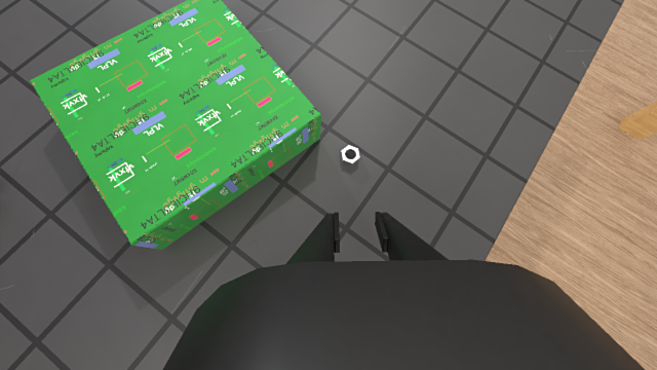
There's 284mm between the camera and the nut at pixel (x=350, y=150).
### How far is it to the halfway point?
142mm.

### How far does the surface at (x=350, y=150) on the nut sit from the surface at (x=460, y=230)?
127mm.

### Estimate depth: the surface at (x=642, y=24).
1633mm.

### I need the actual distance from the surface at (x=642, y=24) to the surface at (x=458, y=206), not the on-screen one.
2305mm.

